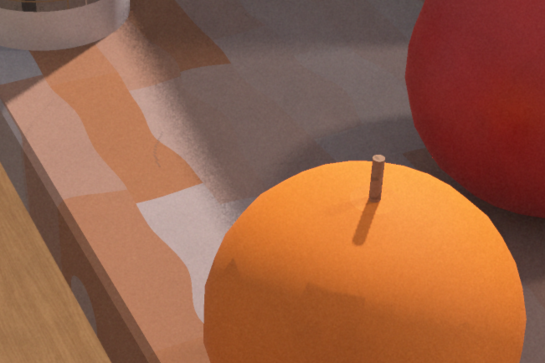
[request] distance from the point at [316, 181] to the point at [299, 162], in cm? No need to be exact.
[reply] 12 cm
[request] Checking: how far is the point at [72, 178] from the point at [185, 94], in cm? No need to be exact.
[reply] 6 cm
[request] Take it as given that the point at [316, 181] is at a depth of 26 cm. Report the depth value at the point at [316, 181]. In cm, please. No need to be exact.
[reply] 26 cm
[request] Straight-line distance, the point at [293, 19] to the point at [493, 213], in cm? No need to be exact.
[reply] 13 cm
